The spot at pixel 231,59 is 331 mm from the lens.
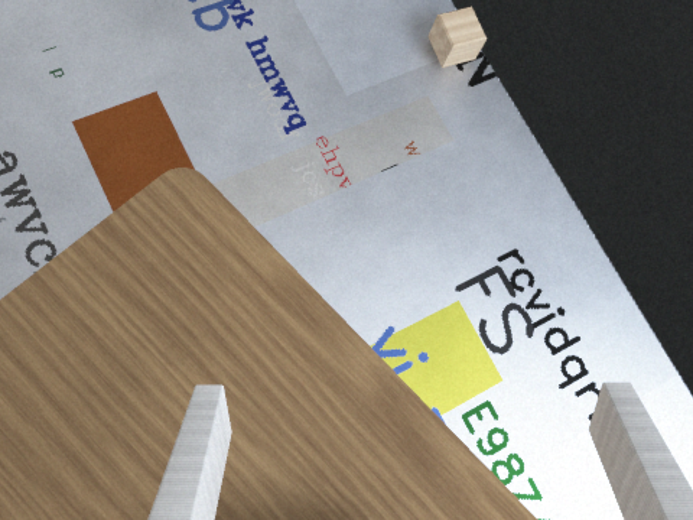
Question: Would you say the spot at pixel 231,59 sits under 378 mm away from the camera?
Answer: yes

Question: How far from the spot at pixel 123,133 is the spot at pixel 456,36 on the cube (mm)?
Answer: approximately 179 mm

